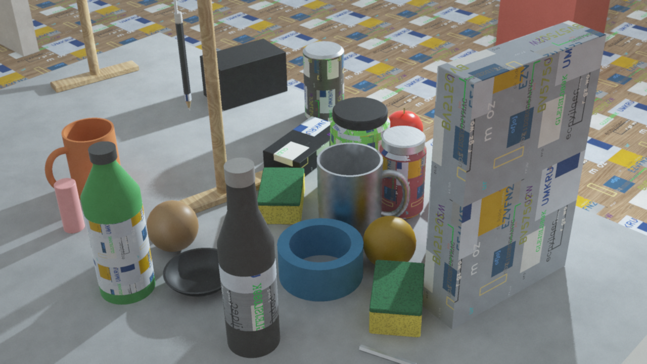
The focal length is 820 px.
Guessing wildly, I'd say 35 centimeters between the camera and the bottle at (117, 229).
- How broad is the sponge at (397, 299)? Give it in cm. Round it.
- 6 centimeters
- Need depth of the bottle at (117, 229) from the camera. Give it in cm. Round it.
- 93 centimeters
